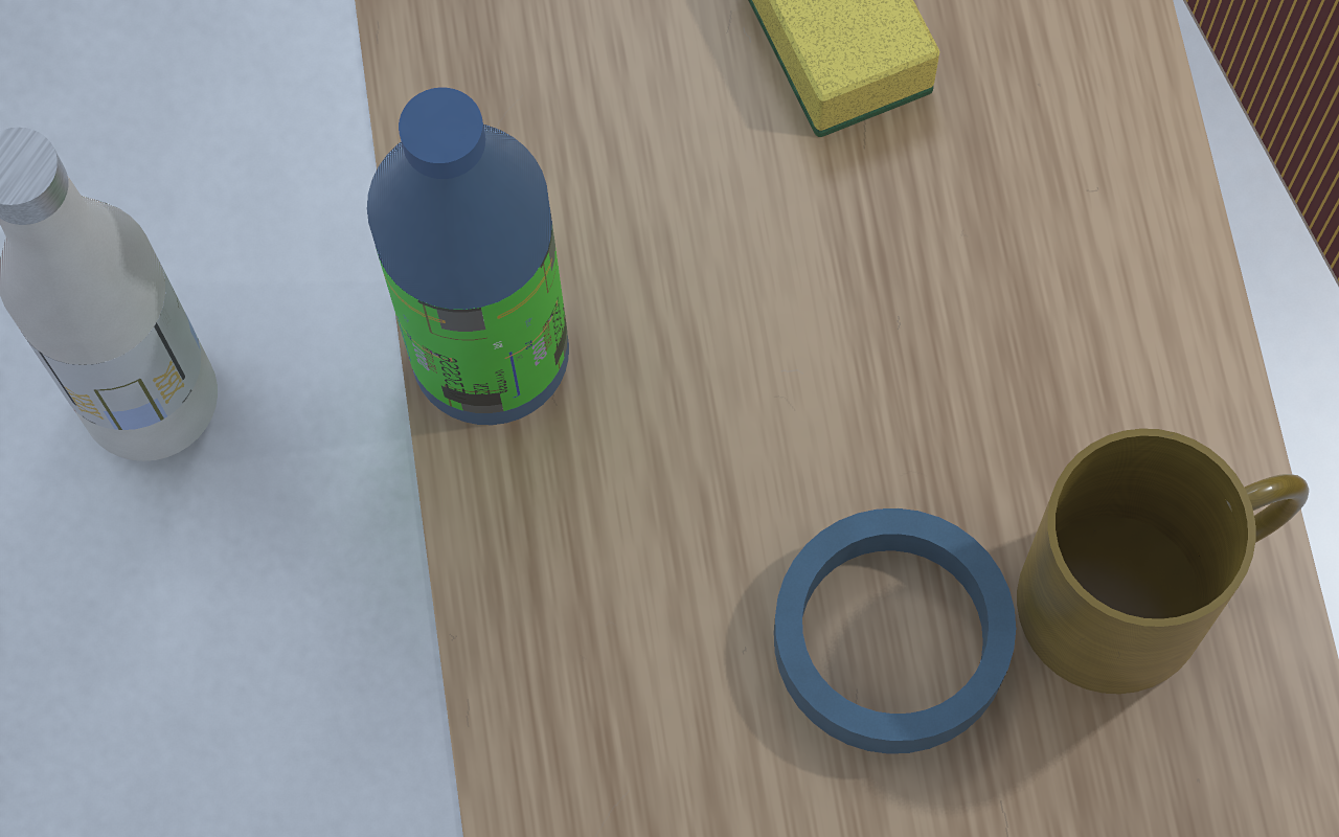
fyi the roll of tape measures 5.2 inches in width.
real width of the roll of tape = 5.2 inches
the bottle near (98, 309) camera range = 51.8 inches
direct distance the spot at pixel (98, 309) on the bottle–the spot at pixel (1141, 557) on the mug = 23.3 inches
